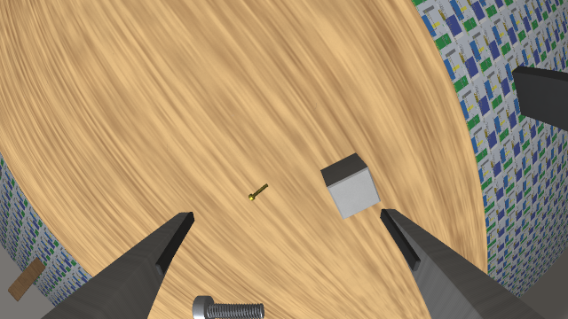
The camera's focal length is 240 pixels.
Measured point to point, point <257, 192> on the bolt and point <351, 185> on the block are 0.076 metres apart.
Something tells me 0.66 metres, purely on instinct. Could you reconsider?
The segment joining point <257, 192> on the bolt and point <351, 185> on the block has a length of 0.076 metres.
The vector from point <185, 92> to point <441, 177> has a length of 0.24 metres.
